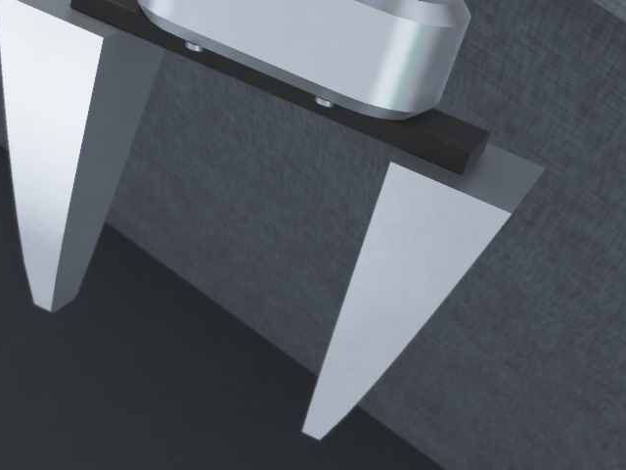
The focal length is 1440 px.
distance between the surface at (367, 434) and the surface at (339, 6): 35 inches
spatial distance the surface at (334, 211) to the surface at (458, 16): 16.3 inches
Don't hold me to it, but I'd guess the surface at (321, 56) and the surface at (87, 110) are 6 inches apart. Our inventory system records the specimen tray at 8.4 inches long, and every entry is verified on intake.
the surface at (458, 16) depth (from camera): 12.9 inches
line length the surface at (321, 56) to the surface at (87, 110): 2.5 inches
